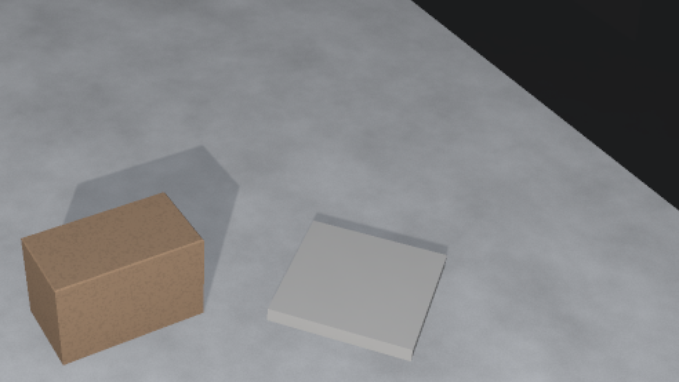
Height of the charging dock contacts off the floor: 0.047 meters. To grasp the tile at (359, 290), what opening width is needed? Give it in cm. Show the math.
Distance from the camera ≈ 64.8 cm
Endpoints: (288, 268), (430, 308)
Apparent span = √((430 − 288)² + (308 − 268)²) = 148 px
Focal length ≈ 1100 px
Actual span = distance from the camera × apparent span ÷ focal length = 64.8 × 148 ÷ 1100 = 8.7 cm
